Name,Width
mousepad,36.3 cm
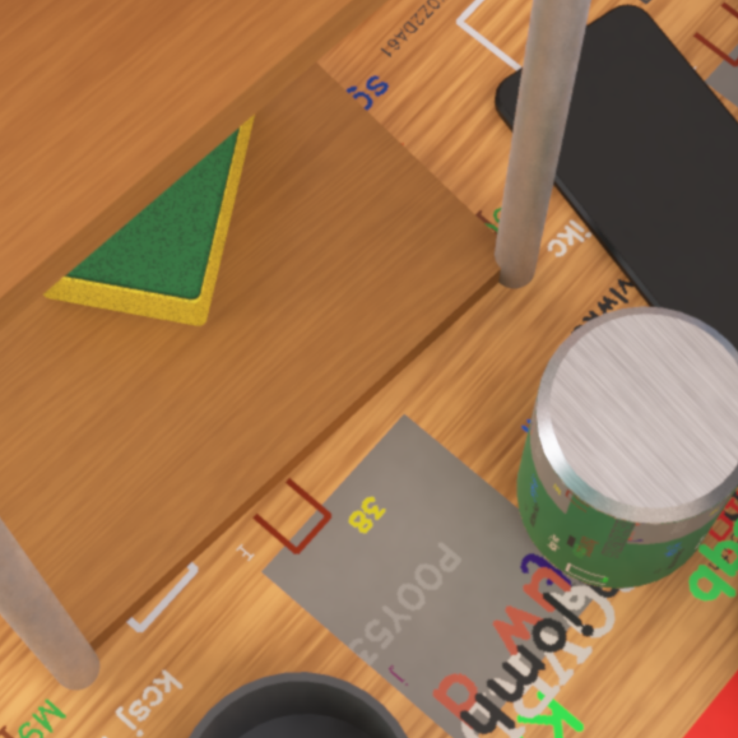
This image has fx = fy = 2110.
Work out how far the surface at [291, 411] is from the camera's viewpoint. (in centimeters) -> 78.3 cm.
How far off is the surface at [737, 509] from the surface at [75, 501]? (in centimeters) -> 24.5 cm.
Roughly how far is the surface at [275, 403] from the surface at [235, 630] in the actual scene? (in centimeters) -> 8.5 cm.
